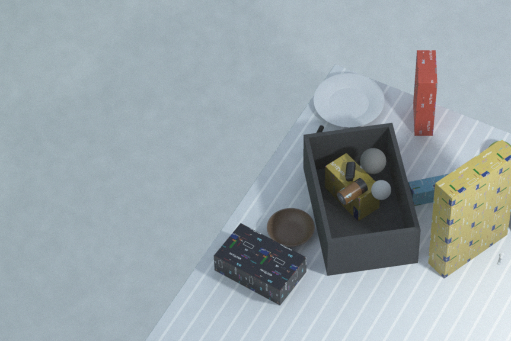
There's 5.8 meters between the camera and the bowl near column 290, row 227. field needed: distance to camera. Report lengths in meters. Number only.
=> 5.8
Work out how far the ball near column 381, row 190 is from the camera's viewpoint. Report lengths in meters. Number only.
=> 5.7
